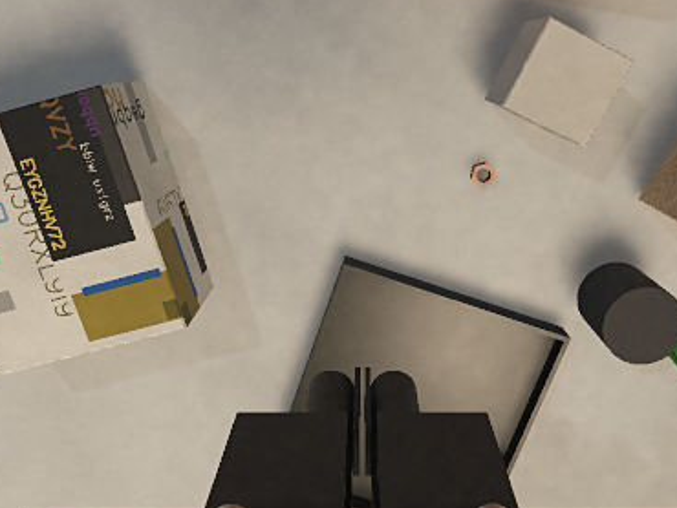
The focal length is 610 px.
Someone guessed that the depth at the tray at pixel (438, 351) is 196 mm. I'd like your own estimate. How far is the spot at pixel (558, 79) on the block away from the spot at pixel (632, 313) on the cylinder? Around 104 mm, point to point.
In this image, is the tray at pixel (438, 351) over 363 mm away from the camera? Nope
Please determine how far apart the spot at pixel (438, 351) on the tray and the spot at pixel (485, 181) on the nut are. They're about 85 mm apart.
